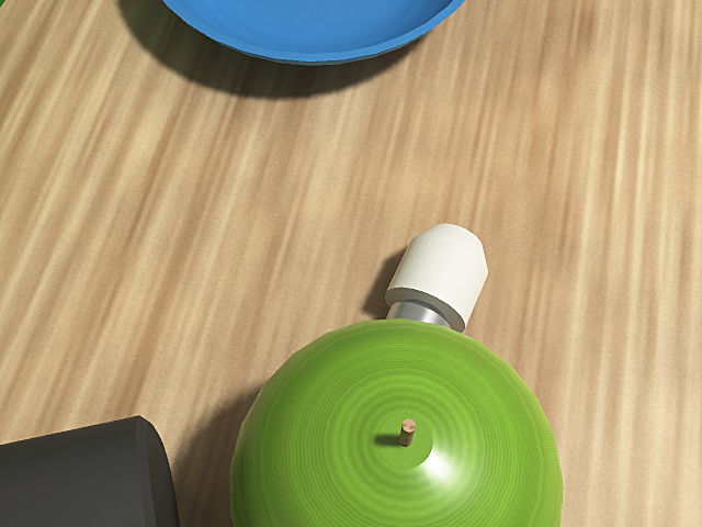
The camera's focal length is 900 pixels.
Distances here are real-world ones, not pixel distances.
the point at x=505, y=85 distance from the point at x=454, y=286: 0.092 m
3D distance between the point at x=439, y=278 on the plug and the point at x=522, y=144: 0.072 m
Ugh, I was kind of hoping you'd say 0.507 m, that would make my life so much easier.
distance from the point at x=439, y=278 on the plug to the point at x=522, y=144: 0.072 m
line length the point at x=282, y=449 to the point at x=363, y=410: 0.018 m
